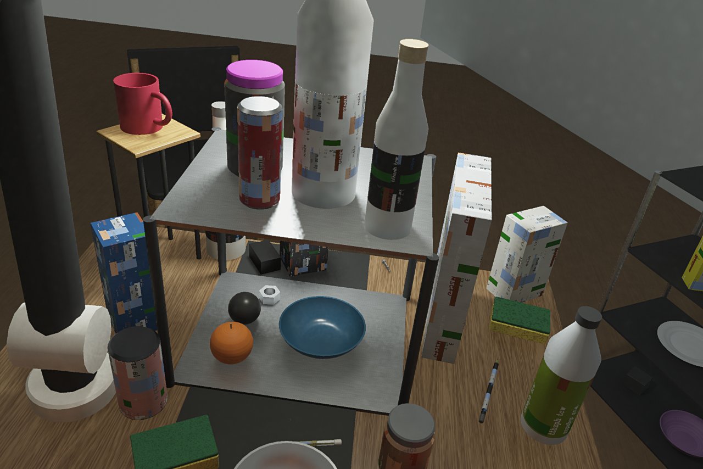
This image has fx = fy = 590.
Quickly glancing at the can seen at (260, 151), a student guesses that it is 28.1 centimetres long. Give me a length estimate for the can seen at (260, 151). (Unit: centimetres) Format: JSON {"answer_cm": 14}
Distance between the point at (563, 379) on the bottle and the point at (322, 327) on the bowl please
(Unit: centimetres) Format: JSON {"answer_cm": 39.5}
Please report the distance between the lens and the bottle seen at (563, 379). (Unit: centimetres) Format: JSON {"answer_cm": 78}
